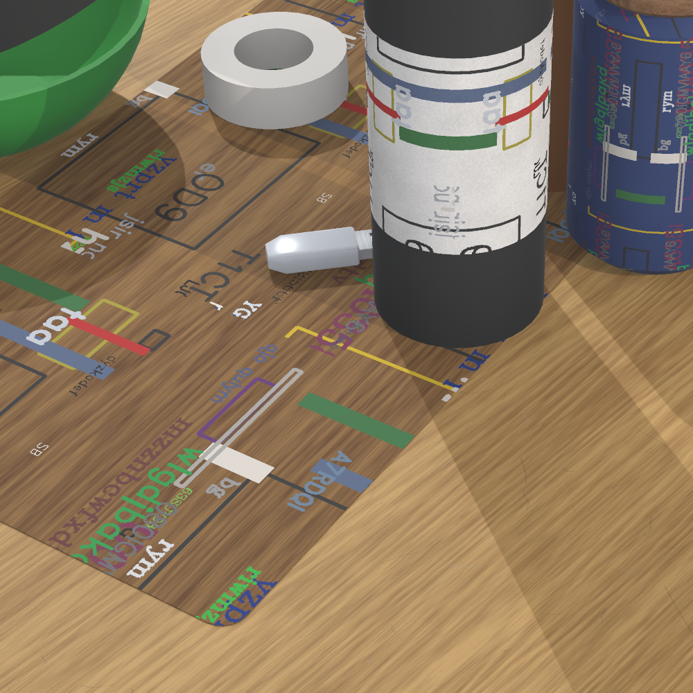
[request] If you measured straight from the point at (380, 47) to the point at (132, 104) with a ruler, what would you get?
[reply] about 21.1 centimeters
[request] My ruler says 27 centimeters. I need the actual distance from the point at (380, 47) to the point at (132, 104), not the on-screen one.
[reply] 27 centimeters
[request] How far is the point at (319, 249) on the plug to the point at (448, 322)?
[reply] about 8.3 centimeters
